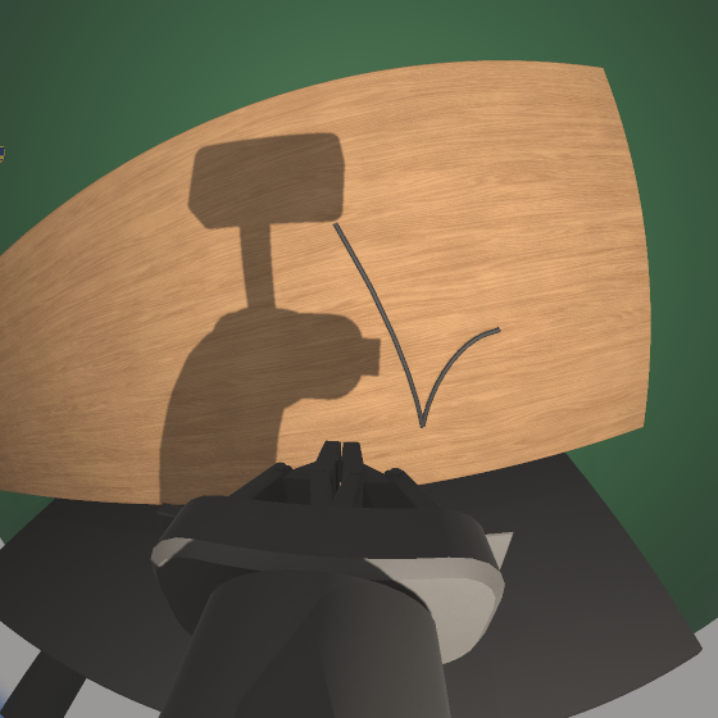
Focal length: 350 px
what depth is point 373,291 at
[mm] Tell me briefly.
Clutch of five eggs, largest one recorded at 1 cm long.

About 421 millimeters from the camera.

